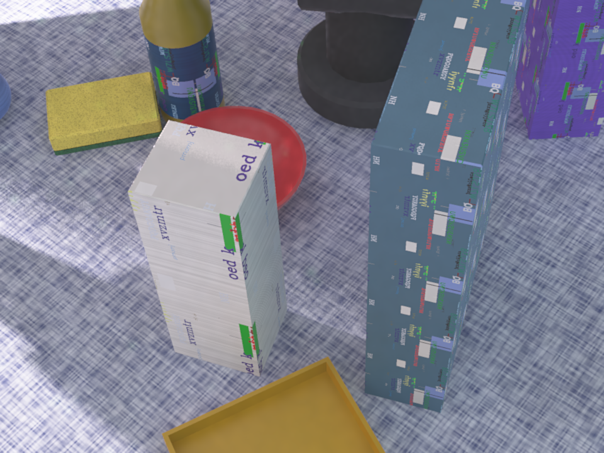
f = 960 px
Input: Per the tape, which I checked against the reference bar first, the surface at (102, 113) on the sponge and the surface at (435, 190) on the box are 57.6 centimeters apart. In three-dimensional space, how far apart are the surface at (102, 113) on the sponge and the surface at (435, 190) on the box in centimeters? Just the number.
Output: 57.6
